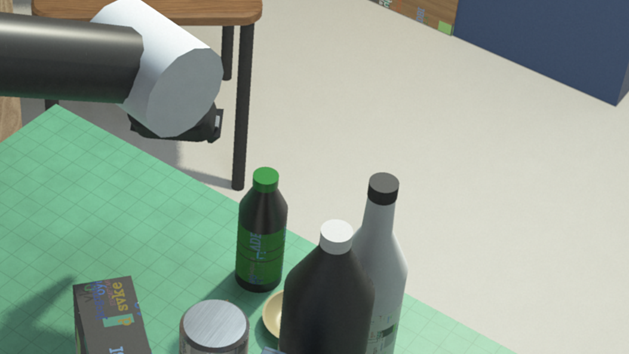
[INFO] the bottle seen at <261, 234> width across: 0.2 ft
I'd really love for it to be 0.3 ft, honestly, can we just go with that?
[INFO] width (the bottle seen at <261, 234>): 0.2 ft
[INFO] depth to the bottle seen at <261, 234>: 4.9 ft
